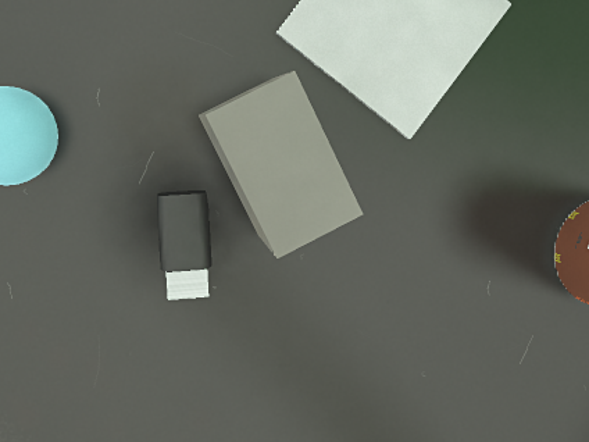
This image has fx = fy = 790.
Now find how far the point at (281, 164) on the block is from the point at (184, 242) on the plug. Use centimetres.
6.5 centimetres
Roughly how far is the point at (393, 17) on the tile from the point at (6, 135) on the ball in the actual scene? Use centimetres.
17.3 centimetres
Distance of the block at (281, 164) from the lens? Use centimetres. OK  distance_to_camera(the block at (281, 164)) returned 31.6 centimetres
31.6 centimetres
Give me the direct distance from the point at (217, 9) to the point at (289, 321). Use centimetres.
15.4 centimetres
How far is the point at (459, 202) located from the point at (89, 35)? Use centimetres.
19.5 centimetres
